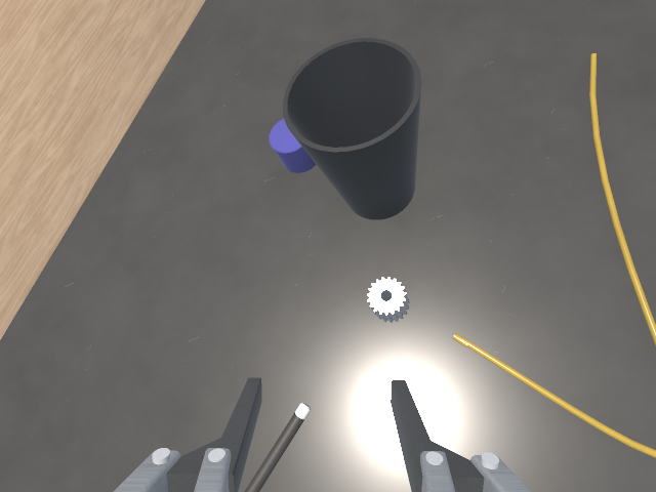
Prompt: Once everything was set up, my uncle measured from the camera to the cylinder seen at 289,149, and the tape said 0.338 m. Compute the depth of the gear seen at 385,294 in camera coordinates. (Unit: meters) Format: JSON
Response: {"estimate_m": 0.29}

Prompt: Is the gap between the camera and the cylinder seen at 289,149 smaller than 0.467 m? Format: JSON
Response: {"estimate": true}

